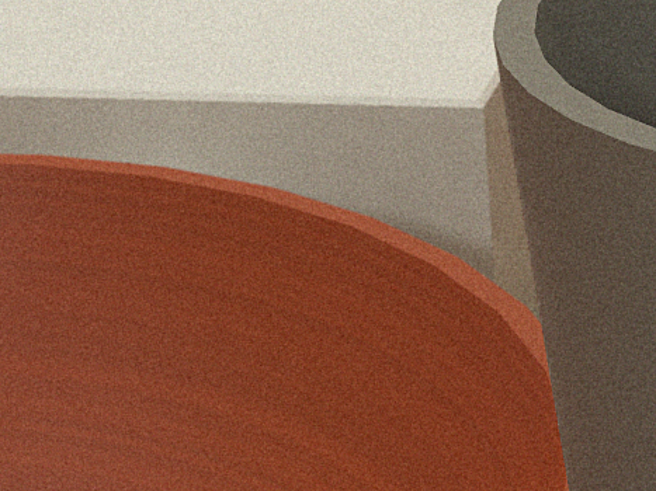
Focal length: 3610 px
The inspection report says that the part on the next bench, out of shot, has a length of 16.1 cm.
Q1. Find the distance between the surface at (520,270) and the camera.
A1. 46.6 cm.

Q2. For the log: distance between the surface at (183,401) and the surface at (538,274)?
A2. 14.5 cm.

